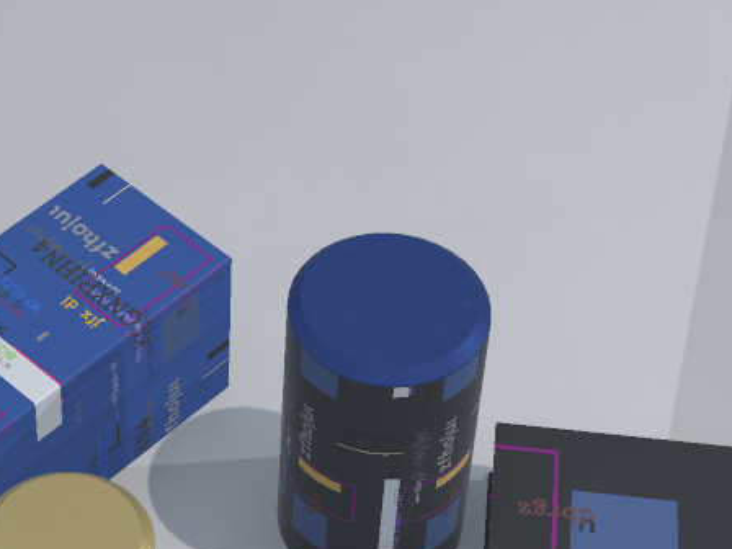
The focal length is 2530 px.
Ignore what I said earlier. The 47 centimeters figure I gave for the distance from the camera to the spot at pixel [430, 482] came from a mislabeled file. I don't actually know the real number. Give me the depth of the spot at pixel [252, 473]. 92.9 centimeters
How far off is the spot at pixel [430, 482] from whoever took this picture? 85.2 centimeters
